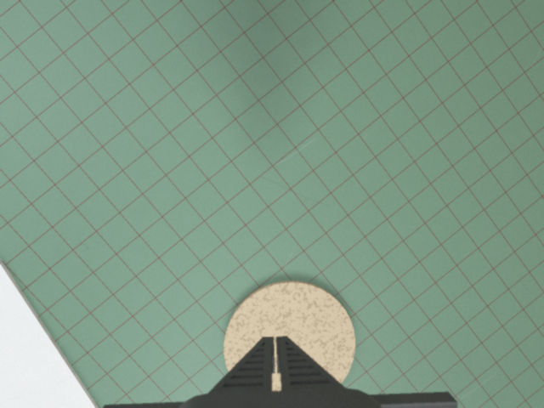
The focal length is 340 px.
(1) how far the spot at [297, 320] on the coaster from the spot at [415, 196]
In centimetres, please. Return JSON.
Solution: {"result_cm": 11.7}
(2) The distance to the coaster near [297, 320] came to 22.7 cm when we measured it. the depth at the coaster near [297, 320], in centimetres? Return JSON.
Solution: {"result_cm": 22.7}
